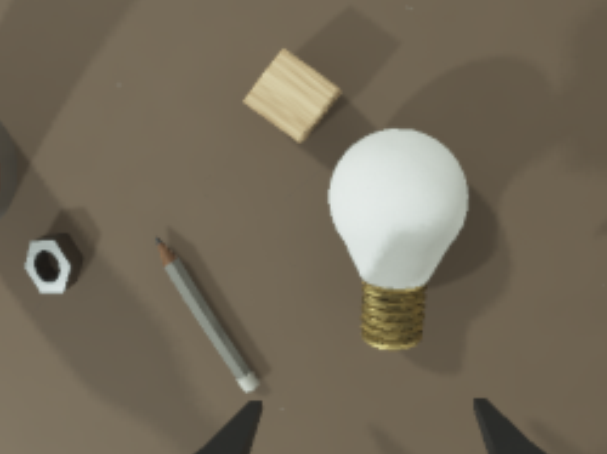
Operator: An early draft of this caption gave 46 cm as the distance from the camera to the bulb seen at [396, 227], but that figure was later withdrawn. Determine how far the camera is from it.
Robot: I'd say 14.4 cm.
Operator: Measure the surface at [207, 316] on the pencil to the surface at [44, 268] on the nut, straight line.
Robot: It's about 9.1 cm.
